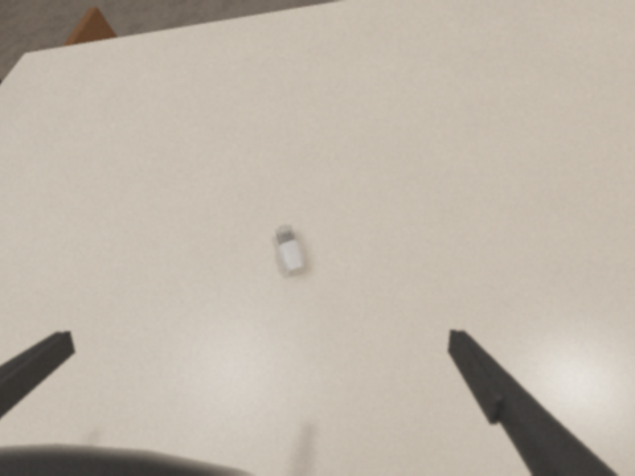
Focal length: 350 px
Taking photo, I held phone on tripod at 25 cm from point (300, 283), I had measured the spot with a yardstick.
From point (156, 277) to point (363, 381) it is 17.6 cm.
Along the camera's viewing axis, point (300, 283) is 25 cm out.
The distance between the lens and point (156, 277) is 27.5 cm.
